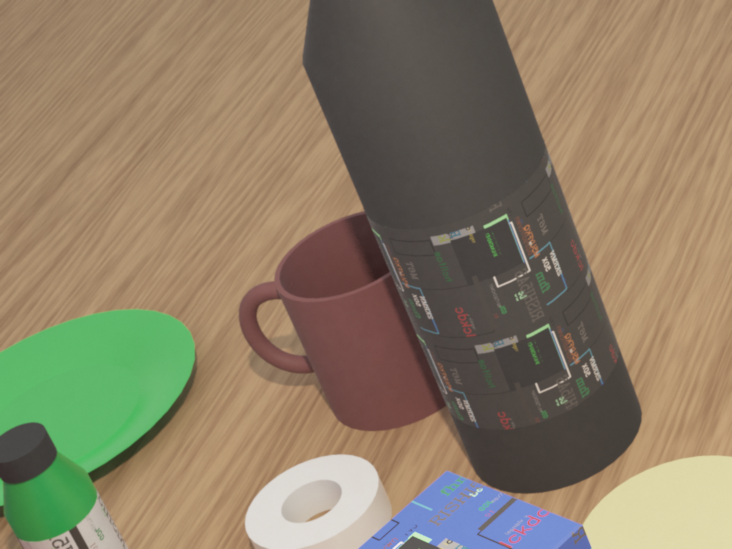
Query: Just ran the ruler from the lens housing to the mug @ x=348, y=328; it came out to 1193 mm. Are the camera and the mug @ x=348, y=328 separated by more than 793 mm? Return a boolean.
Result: true
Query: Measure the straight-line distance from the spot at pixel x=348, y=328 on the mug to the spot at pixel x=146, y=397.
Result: ~211 mm
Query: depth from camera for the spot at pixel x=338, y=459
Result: ~1183 mm
